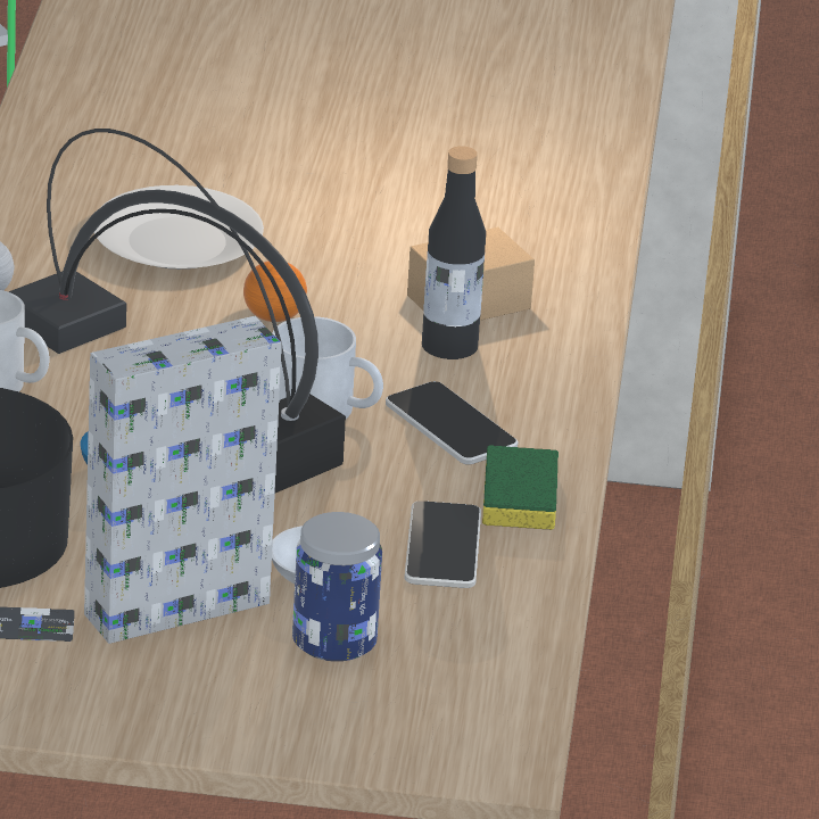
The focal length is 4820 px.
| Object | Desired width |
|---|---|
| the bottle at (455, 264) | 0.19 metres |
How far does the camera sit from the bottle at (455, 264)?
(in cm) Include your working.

Real span ~ 5.8 cm
Opposite edges: (428, 250), (484, 254)
Apparent span = sqrt((484 - 428)**2 + (254 - 250)**2) = 56 px
Distance = focal length * real span / apparent span = 4820 * 5.8 / 56 = 499.2 cm
